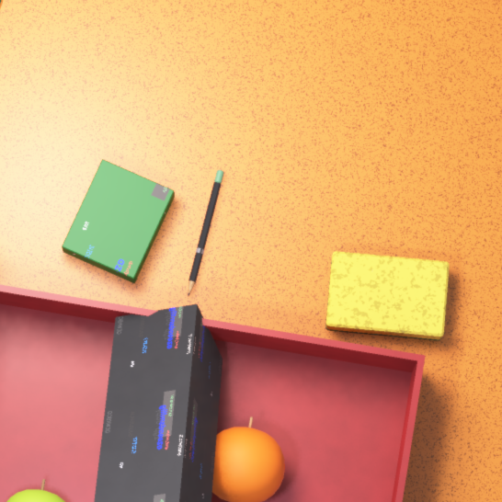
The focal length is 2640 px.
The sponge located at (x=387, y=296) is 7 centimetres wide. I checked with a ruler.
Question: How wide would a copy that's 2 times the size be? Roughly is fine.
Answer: 14 centimetres.

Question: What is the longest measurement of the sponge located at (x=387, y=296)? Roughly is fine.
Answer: Approximately 10 centimetres.

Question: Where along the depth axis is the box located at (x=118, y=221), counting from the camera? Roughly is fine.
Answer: Approximately 235 centimetres.

